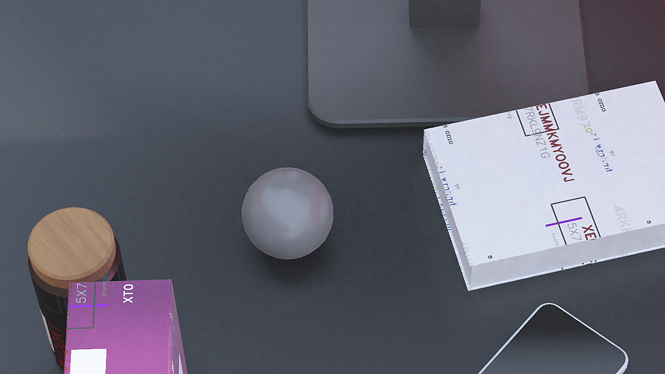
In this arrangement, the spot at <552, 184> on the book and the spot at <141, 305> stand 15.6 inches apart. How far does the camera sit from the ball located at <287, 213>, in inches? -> 59.6 inches.
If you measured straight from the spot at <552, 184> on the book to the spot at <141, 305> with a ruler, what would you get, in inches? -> 15.6 inches
